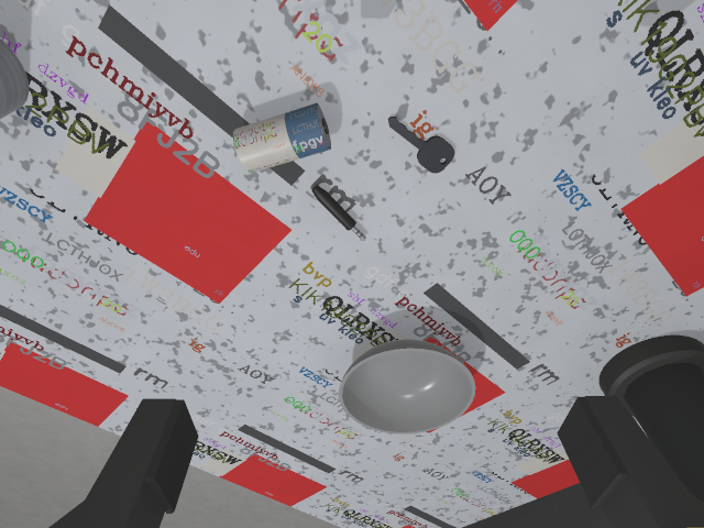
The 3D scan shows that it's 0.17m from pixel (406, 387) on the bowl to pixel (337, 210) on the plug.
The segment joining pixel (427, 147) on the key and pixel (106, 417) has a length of 0.36m.
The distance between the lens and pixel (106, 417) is 0.353m.
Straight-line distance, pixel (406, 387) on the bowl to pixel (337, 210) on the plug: 0.17m.
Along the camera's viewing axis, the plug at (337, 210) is 0.223m out.
